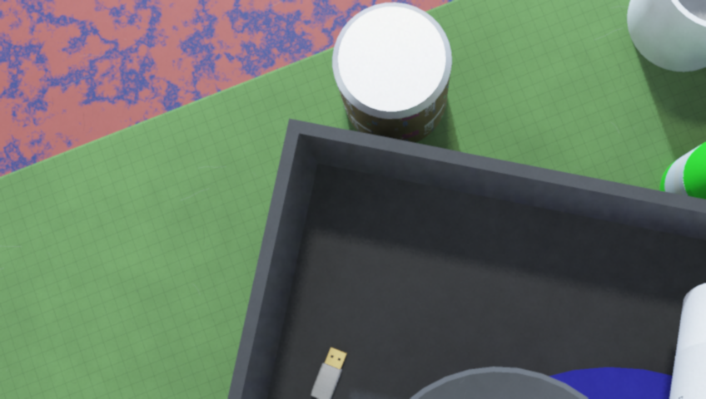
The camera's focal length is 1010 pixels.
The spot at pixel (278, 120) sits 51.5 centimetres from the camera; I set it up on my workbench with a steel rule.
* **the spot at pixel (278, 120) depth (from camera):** 51.5 centimetres
